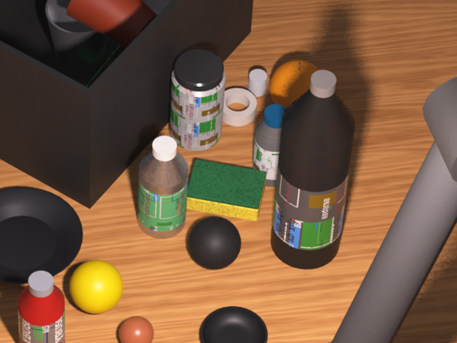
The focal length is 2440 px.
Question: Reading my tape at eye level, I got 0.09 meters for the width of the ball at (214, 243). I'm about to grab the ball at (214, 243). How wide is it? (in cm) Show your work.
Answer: Actual span ≈ 9.0 cm, as given
No estimate is needed, so the answer is 9.0 cm.
